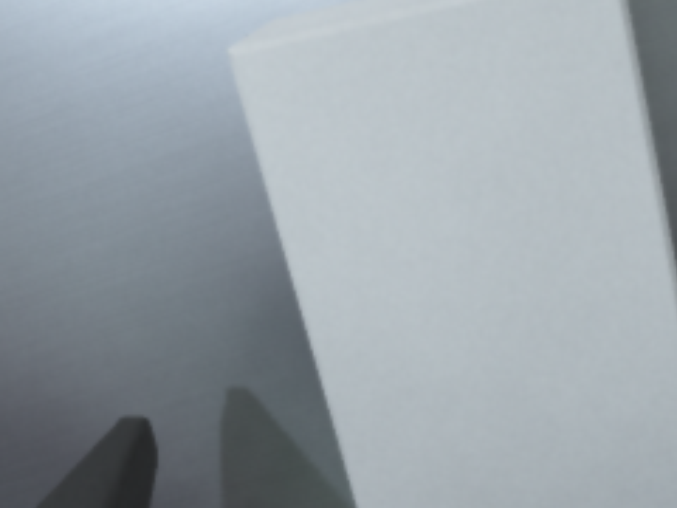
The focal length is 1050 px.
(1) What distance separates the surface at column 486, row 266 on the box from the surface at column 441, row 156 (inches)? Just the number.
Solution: 0.5
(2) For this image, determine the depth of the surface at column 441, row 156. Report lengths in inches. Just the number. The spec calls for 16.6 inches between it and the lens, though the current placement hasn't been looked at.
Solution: 4.4
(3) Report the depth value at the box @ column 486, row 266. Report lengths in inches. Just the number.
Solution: 4.5
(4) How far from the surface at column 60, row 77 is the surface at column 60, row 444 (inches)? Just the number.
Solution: 2.2
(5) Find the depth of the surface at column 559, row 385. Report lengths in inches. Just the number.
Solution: 4.7
